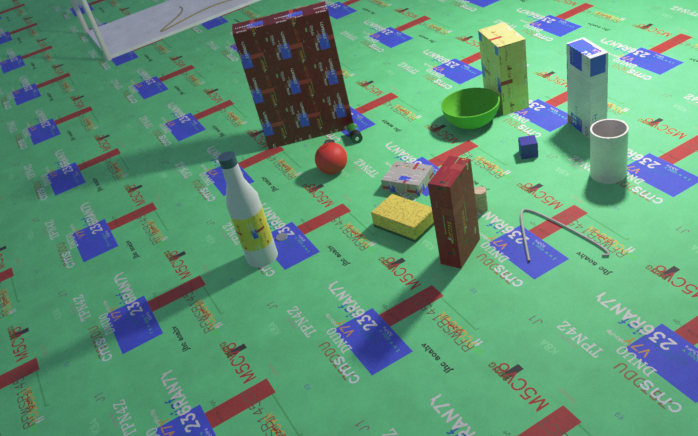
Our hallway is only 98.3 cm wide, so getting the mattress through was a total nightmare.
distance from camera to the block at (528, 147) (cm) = 144.4
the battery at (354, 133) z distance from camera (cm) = 162.3
